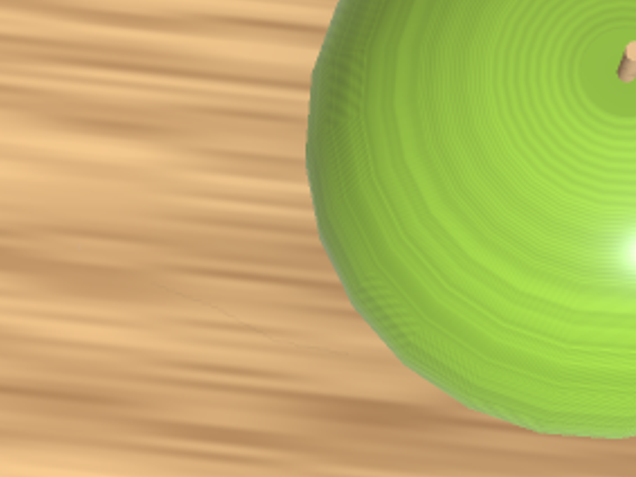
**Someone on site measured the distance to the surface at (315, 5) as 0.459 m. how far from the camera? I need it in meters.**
0.459 m.

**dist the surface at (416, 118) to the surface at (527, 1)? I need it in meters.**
0.019 m.

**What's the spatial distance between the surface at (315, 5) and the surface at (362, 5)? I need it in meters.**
0.054 m.

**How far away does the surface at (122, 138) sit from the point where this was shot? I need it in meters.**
0.455 m.

